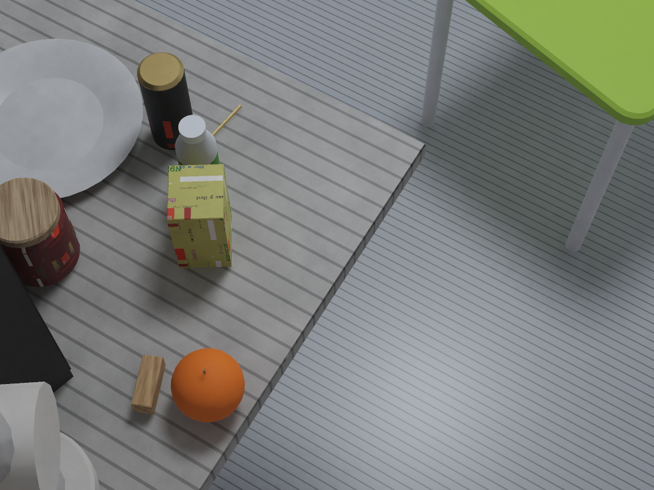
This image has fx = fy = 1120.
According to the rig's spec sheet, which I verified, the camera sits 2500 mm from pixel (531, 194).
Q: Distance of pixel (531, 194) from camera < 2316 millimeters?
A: no
